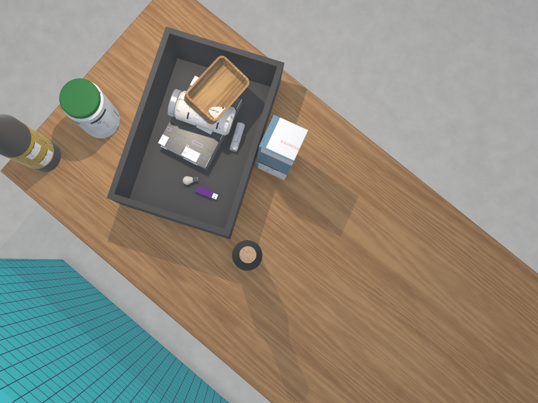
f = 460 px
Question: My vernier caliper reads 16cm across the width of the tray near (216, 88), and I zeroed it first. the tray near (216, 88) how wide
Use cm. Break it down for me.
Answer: Real size = 16.0 cm (from the question)
So the width is 16.0 cm.
